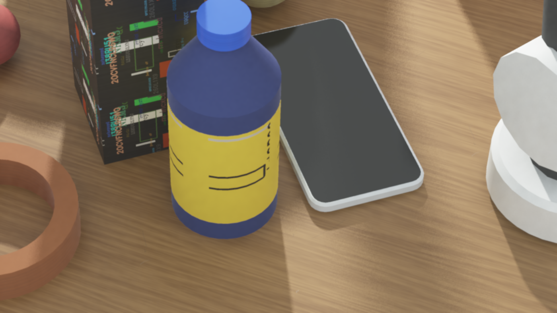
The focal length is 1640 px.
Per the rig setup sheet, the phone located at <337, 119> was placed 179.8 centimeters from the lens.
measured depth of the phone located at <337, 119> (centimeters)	179.8
